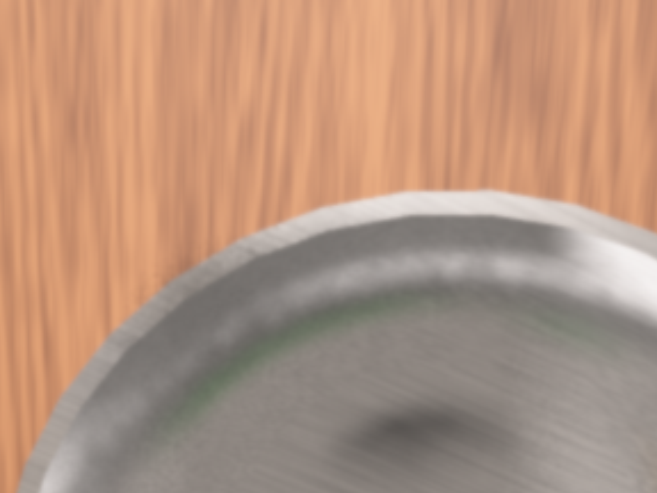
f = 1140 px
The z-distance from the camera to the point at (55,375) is 18.2 cm.
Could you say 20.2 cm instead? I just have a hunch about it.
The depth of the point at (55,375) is 18.2 cm.
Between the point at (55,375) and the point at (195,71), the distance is 5.3 cm.
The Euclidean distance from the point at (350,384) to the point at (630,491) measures 4.8 cm.
